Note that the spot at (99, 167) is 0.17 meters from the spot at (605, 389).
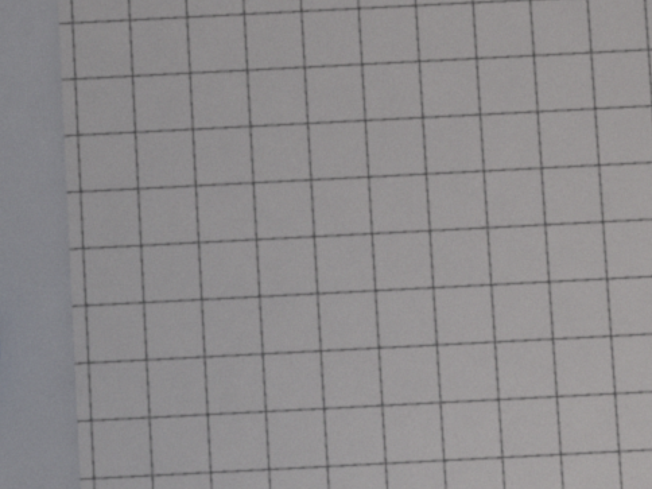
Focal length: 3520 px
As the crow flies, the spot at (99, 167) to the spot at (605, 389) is 0.17 meters.
